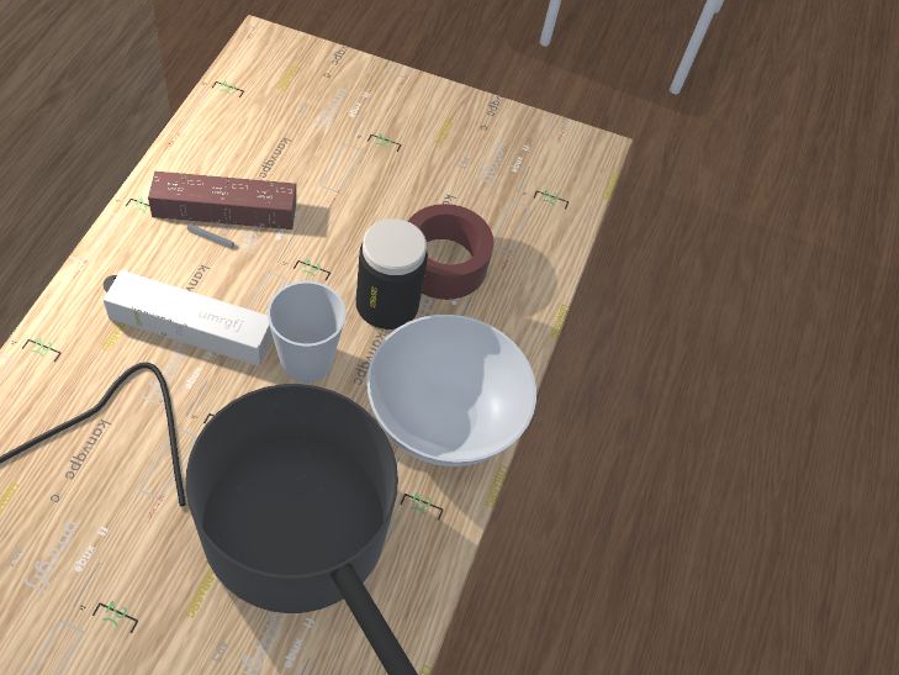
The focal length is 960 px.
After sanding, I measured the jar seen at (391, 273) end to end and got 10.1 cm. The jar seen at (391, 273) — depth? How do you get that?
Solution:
Physical size ≈ 10.1 cm (from the question)
Edges: (381, 327), (399, 220)
Size in the image = √((399 − 381)² + (327 − 220)²) = 109 px
Distance = focal length × physical size ÷ size in the image = 960 × 10.1 ÷ 109 = 89.0 cm
